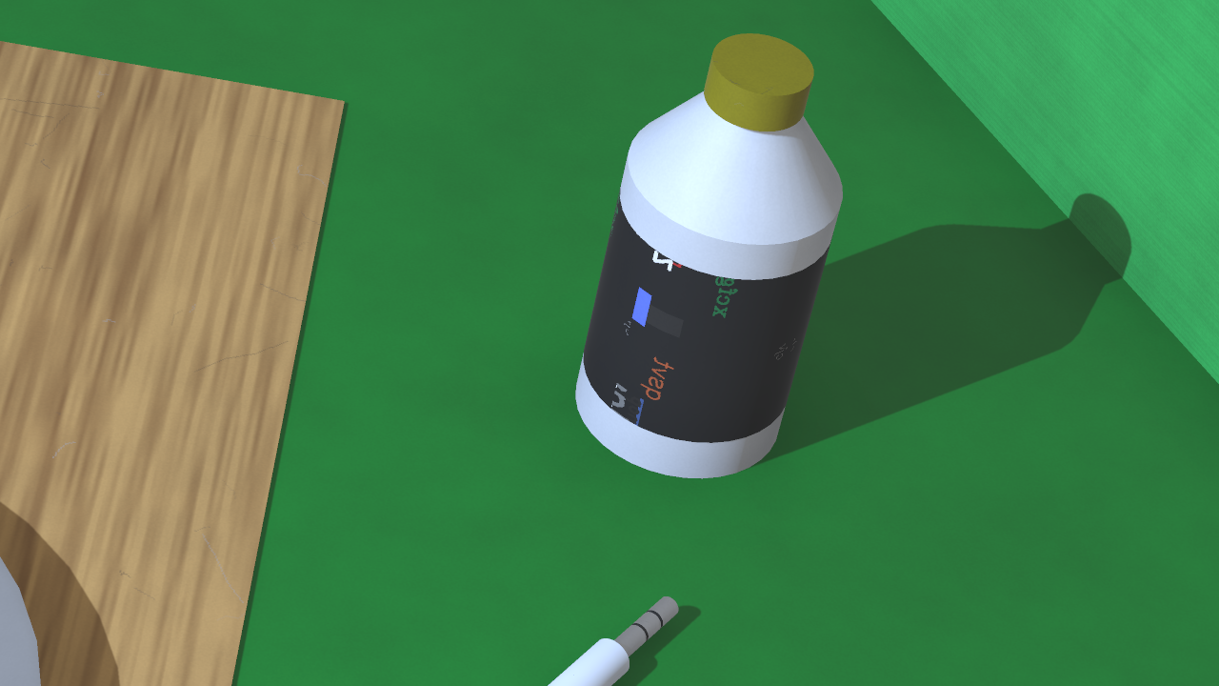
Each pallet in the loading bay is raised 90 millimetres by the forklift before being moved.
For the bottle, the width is 64 millimetres.
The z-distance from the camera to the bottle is 1026 millimetres.
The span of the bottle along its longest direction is 142 millimetres.
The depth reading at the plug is 999 millimetres.
